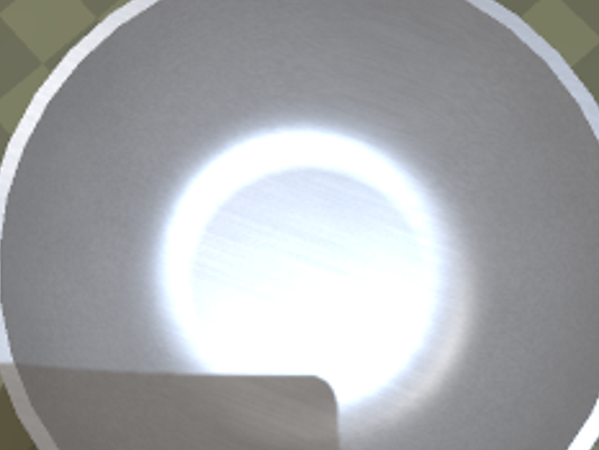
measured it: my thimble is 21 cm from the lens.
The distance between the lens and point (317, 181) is 22.7 cm.
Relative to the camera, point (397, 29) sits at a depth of 21.6 cm.
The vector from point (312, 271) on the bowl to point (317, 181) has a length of 2 cm.
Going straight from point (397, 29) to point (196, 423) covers 8.9 cm.
